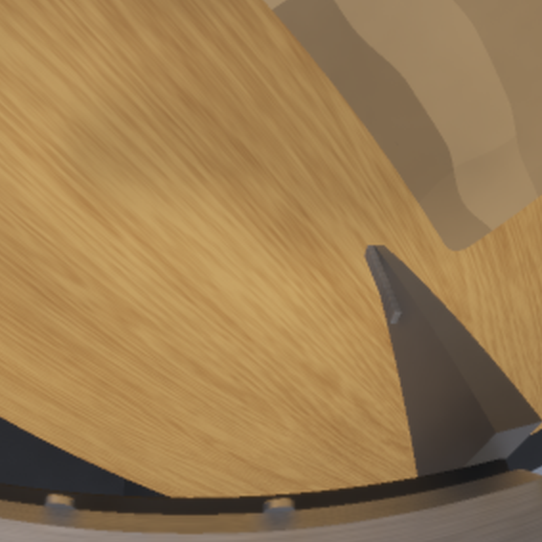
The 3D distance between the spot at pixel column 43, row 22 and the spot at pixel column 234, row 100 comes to 0.071 m.
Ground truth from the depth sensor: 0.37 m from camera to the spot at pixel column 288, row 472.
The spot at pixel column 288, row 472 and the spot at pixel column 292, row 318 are 0.198 m apart.
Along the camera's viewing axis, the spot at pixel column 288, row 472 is 0.37 m out.
